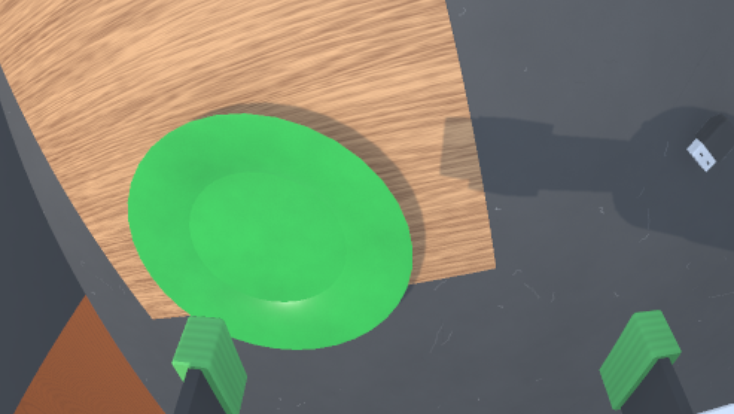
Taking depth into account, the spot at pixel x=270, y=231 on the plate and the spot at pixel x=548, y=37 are 17.6 centimeters apart.
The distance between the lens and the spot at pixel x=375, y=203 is 21.6 centimeters.
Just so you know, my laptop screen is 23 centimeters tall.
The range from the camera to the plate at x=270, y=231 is 24.2 centimeters.
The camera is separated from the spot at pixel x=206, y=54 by 19.1 centimeters.
